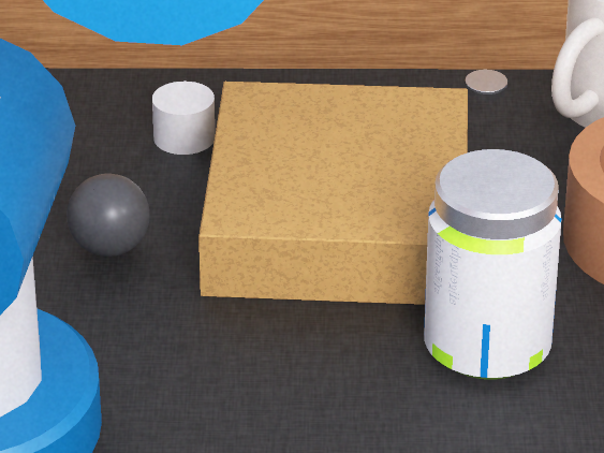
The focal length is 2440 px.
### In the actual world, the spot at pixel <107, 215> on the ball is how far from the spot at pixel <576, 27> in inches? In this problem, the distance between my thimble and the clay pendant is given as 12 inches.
About 10.9 inches, straight-line.

